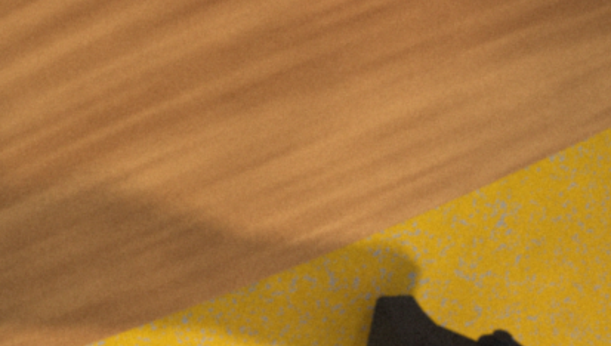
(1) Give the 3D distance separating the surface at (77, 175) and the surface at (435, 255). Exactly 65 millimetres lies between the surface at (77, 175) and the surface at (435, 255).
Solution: 65 millimetres.
